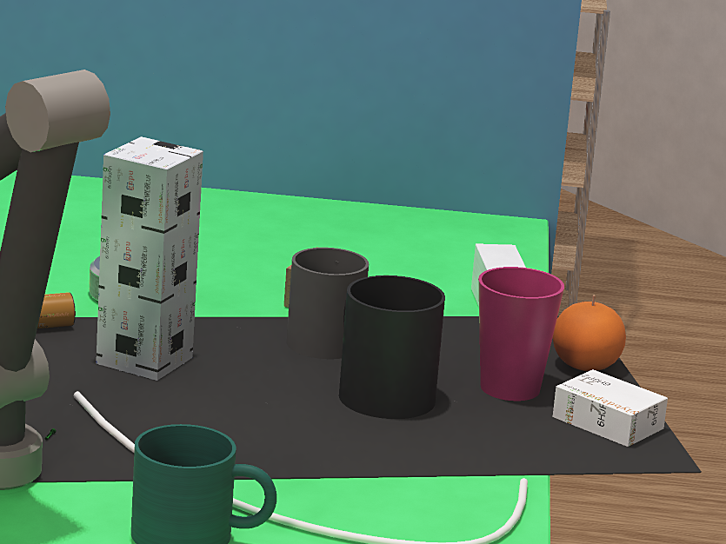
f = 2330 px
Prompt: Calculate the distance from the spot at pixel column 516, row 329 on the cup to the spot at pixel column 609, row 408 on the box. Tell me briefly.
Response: I get 0.12 metres.

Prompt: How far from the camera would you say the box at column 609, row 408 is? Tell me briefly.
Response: Around 2.12 metres.

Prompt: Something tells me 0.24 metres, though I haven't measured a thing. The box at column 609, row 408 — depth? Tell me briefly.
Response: That's 2.12 metres.

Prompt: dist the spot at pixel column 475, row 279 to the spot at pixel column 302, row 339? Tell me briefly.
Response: roughly 0.26 metres

